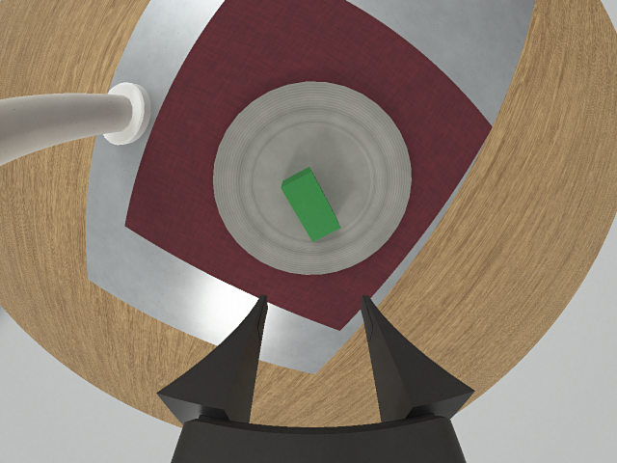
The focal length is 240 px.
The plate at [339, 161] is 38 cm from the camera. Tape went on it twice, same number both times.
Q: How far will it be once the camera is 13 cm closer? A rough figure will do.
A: 25 cm.
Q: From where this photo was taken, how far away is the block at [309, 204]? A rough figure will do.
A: Approximately 36 cm.
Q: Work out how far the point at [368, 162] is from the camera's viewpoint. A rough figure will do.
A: Approximately 38 cm.
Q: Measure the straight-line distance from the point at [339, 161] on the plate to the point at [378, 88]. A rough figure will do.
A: Approximately 14 cm.
